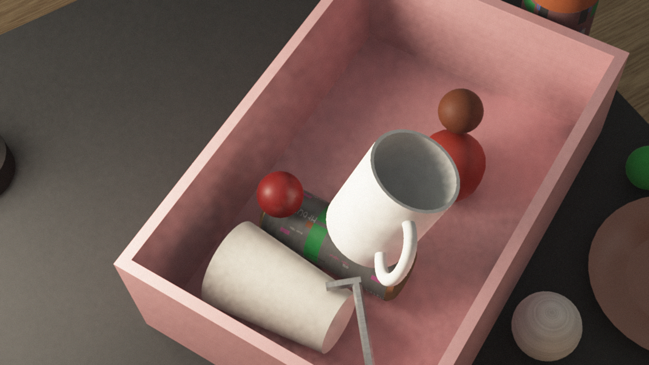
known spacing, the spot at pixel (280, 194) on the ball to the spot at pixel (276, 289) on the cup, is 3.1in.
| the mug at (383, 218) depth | 27.8in. |
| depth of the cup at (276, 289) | 29.6in. |
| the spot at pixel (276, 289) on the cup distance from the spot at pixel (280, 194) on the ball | 3.1in. |
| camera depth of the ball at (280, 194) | 30.5in. |
